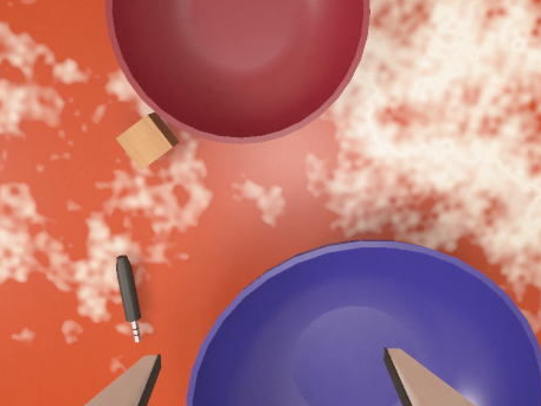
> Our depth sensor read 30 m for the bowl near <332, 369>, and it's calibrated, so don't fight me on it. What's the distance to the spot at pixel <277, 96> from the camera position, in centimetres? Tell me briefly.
Looks like 25.7 centimetres.
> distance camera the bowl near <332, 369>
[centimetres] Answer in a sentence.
I think there's been a mix-up: it looks like 30.1 centimetres, not 30 m.
